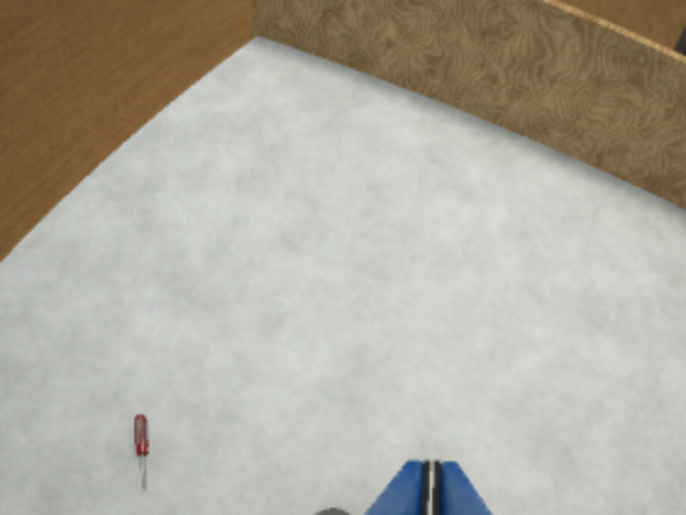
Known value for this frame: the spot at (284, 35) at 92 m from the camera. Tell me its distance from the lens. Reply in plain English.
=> It looks closer to 91.9 cm, so I'd double-check that 92 m.
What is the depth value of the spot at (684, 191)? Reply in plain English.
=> I'd estimate 74.6 cm.
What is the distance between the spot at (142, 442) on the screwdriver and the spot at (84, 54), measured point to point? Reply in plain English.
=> Around 220.3 cm.
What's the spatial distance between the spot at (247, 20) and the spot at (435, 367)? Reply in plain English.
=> 225.1 cm or so.
